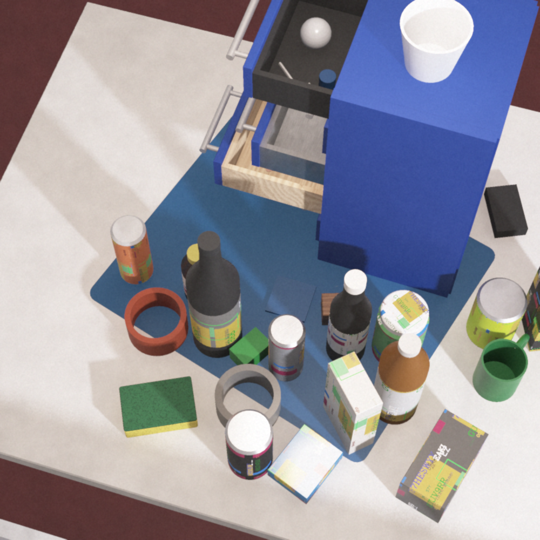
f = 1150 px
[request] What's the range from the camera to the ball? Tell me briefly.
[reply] Around 1.54 m.
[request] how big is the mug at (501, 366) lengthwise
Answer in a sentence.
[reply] It comes to about 0.1 m.
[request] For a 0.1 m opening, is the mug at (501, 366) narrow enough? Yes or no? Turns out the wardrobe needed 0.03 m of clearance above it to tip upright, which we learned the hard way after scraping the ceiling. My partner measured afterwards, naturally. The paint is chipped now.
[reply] Yes
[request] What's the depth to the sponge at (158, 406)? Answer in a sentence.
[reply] The depth is 1.68 m.
